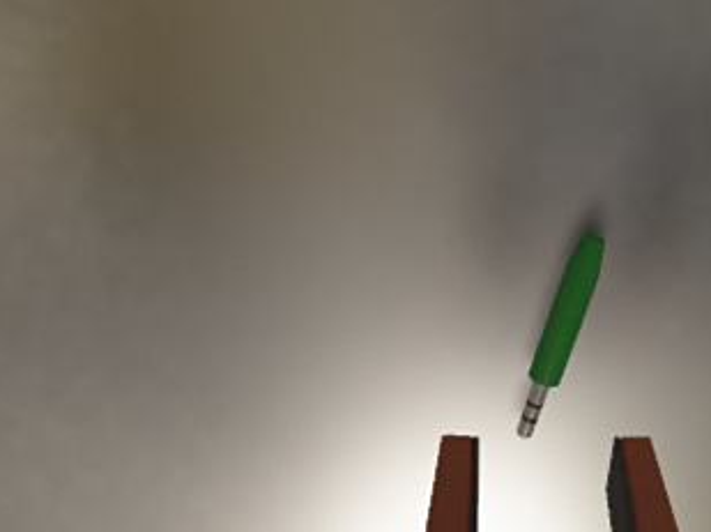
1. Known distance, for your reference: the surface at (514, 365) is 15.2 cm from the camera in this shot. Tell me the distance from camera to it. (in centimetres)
15.2 cm
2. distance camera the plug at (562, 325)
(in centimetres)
About 14 cm
